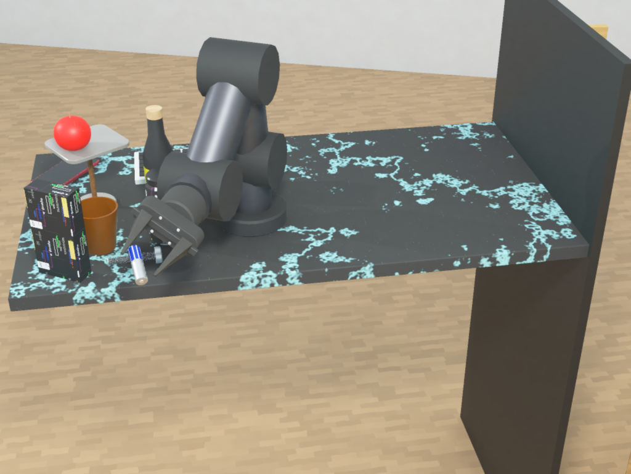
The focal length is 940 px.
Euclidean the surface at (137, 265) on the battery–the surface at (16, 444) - 149cm
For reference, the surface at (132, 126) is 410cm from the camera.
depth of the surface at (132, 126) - 410cm
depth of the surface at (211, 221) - 170cm
